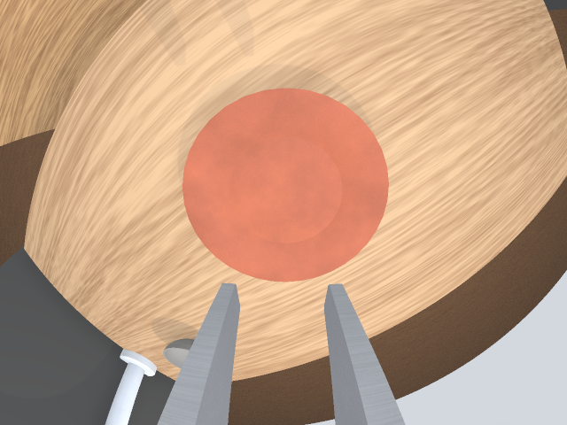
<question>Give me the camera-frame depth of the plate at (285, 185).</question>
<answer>roughly 7.2 inches</answer>
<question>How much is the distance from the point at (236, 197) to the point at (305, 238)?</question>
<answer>roughly 2.9 inches</answer>
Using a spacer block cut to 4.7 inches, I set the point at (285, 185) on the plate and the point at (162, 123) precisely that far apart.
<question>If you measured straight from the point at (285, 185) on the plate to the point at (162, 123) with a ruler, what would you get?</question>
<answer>4.7 inches</answer>
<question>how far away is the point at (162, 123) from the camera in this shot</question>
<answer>roughly 6.3 inches</answer>
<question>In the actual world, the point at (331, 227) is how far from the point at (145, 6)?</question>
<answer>roughly 10.6 inches</answer>
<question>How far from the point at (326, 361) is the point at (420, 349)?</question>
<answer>roughly 40.6 inches</answer>
